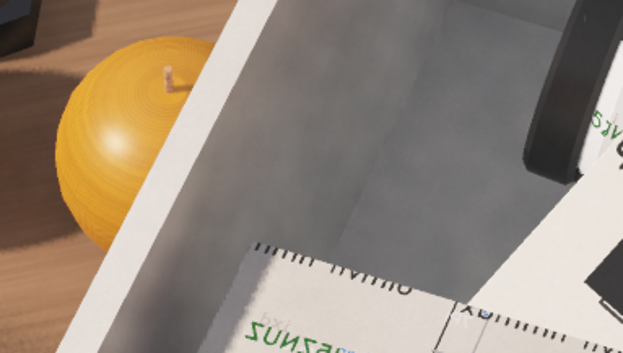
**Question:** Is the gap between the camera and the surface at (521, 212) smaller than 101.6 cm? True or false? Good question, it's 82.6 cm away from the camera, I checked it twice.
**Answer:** True

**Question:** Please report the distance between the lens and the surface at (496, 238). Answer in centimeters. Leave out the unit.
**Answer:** 82.2

